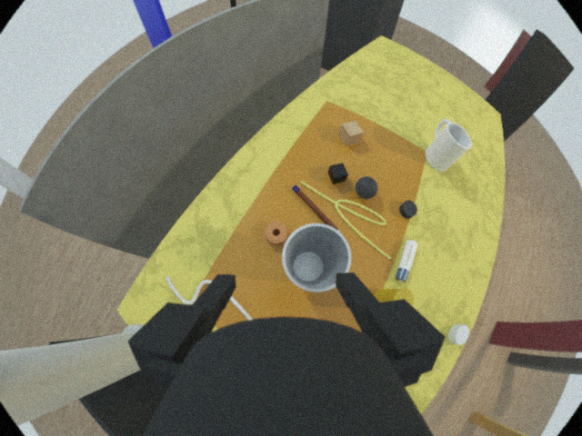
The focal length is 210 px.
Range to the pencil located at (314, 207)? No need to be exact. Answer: 0.35 m
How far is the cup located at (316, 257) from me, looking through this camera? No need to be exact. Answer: 0.33 m
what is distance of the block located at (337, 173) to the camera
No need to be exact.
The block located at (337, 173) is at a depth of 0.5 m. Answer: 0.5 m
